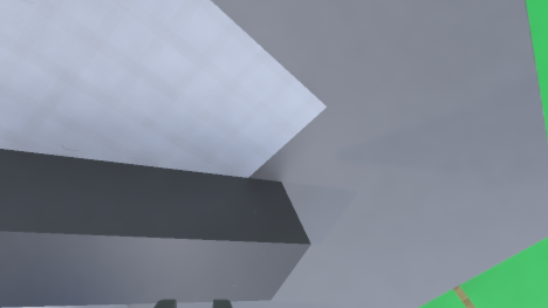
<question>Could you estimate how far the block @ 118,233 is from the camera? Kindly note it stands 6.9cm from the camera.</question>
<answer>6.9cm</answer>
